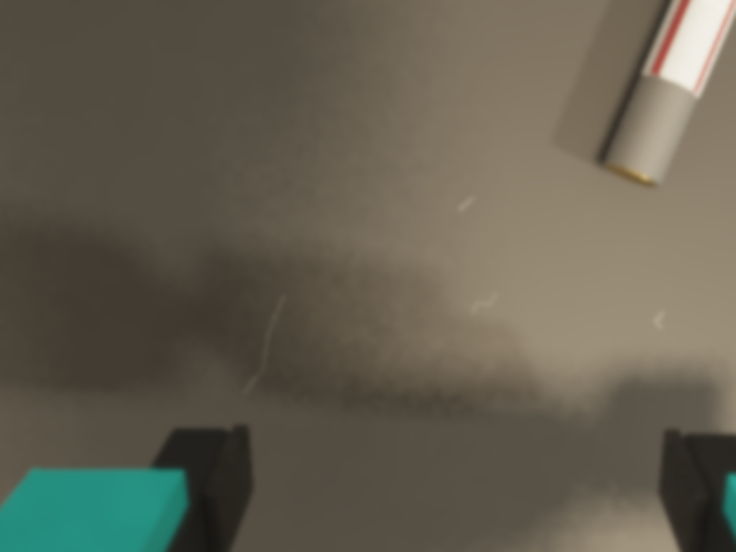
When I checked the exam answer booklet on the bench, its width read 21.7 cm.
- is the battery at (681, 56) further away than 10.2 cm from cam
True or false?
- True.
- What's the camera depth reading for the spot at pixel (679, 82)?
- That's 15.7 cm.
